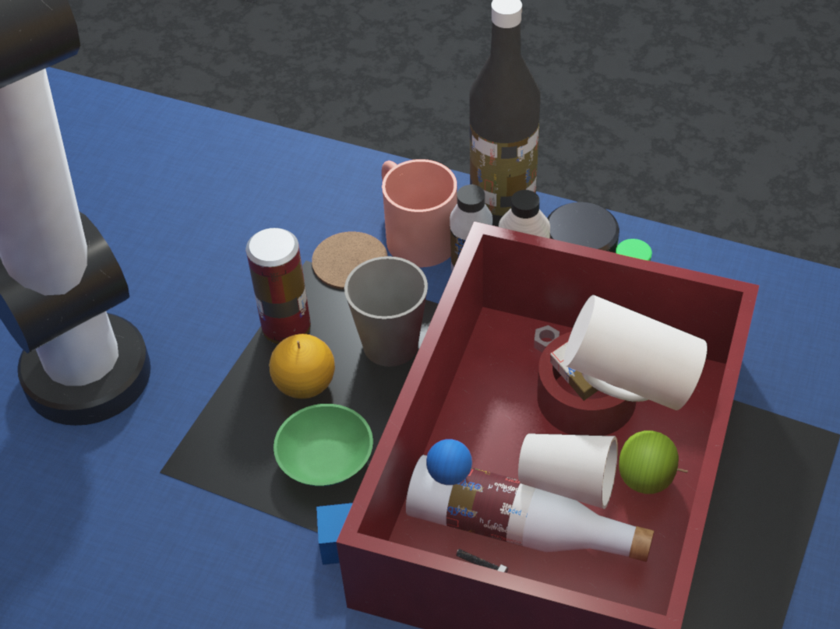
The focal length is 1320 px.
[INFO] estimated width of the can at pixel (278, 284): 5 cm
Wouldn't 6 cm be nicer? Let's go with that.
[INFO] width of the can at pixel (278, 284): 5 cm
